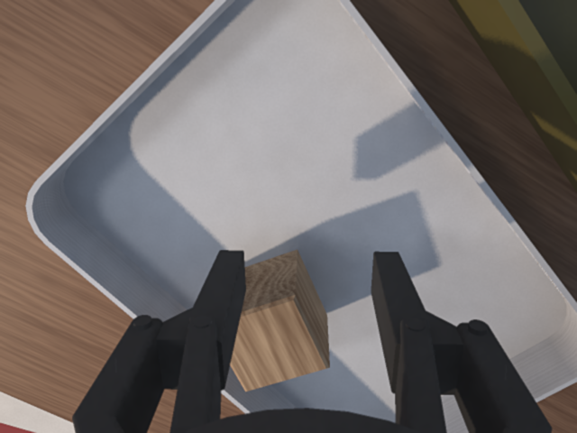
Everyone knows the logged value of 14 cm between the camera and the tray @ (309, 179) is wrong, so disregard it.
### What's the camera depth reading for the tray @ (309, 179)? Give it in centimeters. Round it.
That's 19 cm.

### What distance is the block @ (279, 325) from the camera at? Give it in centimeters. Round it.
Depth: 18 cm.

